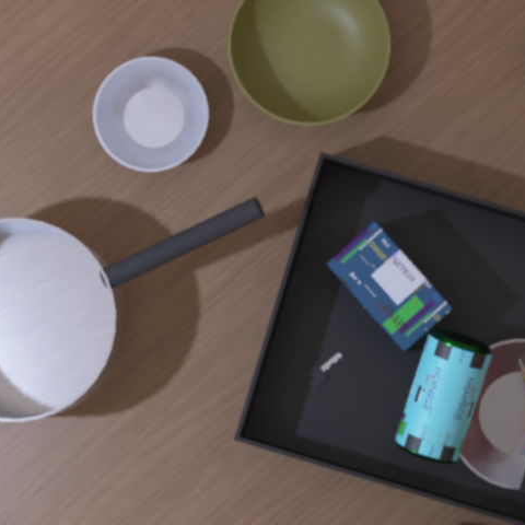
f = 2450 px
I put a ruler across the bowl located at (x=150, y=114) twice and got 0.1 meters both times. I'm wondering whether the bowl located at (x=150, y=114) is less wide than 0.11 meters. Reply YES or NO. YES
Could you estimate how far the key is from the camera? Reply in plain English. 2.15 meters from the camera.
